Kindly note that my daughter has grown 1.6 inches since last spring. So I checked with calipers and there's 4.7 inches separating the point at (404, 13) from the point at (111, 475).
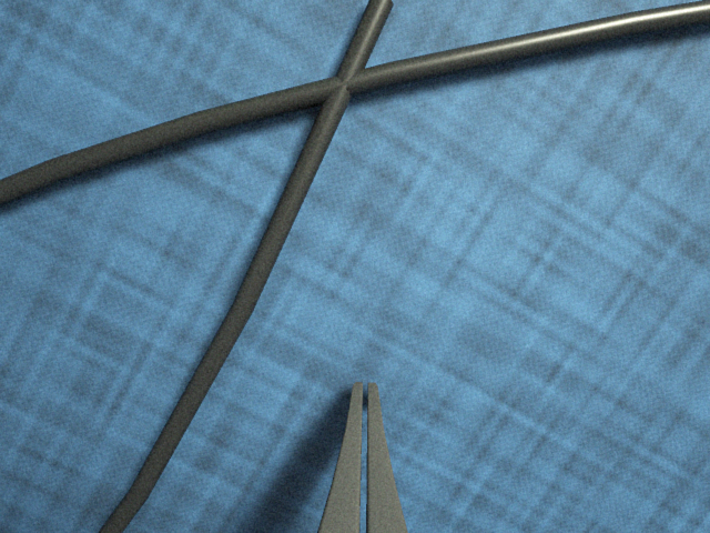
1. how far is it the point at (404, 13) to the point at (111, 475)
4.7 inches
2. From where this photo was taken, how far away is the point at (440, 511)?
about 4.2 inches
